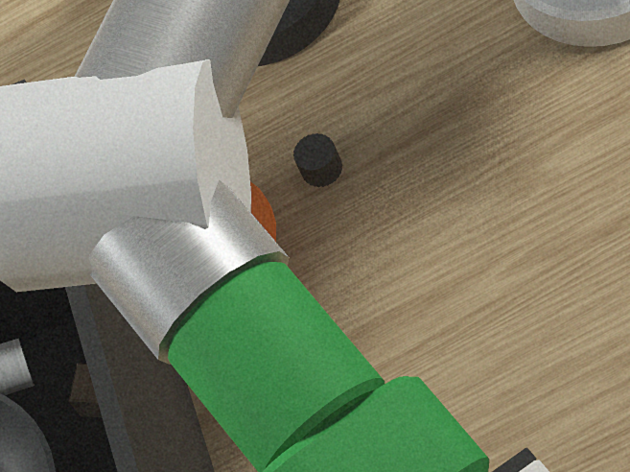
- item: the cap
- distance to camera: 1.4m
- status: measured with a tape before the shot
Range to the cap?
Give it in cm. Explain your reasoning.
Distance ≈ 140.0 cm, as given
Answer: 140.0 cm
